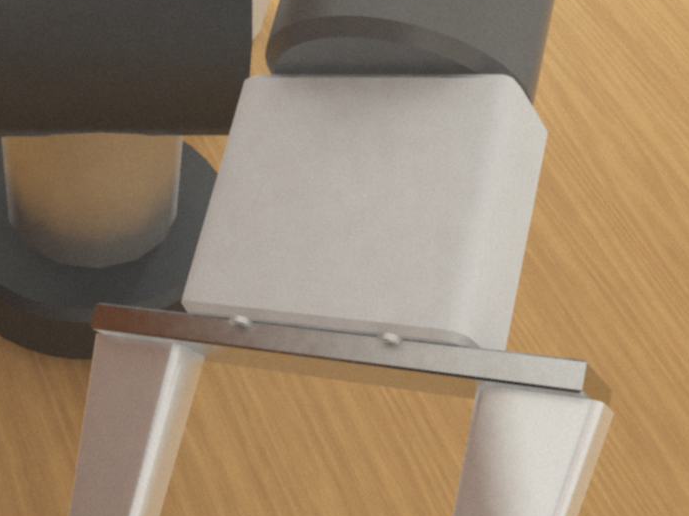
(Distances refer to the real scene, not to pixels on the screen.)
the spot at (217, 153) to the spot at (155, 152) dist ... 13.9 cm
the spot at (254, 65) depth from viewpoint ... 61.1 cm
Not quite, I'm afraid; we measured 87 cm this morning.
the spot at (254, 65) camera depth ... 87 cm
